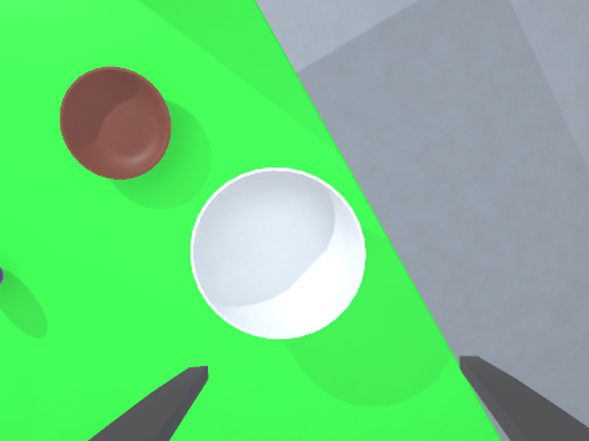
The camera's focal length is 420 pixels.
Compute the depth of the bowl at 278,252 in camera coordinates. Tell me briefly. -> Maybe 476 mm.
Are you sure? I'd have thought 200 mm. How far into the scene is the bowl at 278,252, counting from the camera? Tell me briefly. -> Somewhere near 476 mm.
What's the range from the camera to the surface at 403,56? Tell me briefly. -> 1018 mm.
